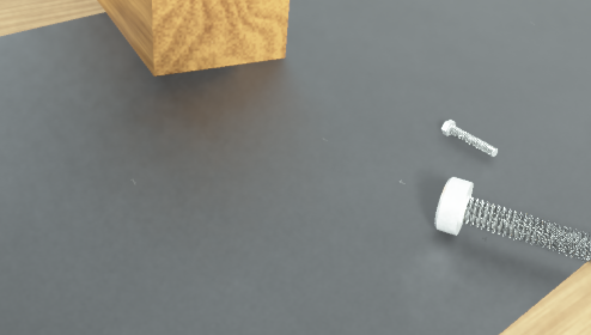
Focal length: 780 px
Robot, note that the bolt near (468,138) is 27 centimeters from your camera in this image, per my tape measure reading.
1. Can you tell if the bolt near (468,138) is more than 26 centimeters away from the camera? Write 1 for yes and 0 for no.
1
